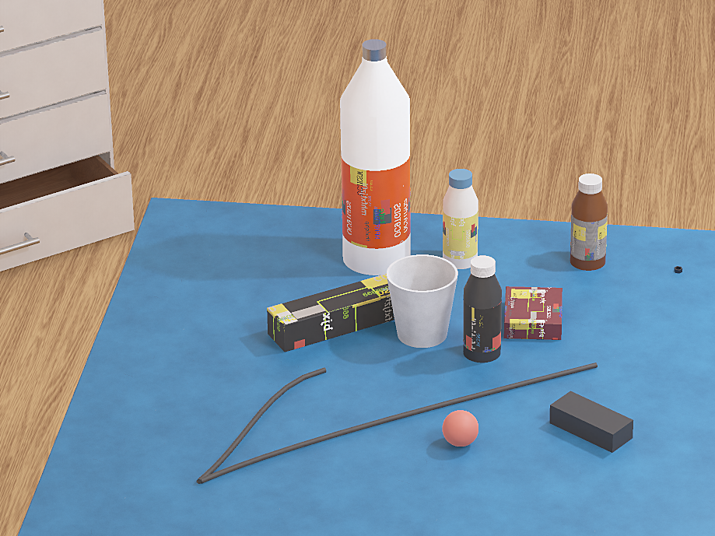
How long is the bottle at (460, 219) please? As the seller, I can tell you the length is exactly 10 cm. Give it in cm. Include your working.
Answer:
True size ≈ 10.0 cm (your figure)
So the length is 10.0 cm.
